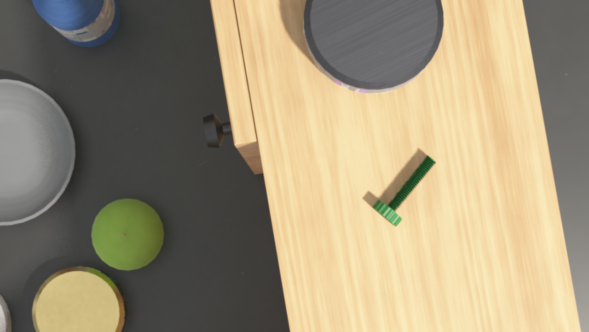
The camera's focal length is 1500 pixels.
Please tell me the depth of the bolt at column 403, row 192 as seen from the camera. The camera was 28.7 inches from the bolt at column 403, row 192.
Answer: 28.7 inches.
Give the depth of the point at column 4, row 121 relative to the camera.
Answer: 44.2 inches.
